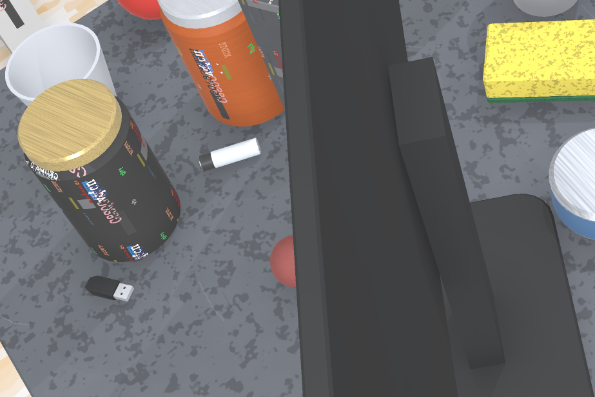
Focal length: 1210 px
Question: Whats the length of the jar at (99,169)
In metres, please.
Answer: close to 0.156 m

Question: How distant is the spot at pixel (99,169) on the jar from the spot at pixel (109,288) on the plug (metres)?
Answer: 0.122 m or so.

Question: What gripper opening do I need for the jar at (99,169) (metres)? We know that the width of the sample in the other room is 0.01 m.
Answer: Close to 0.08 m.

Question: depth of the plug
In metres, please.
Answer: About 0.947 m from the camera.

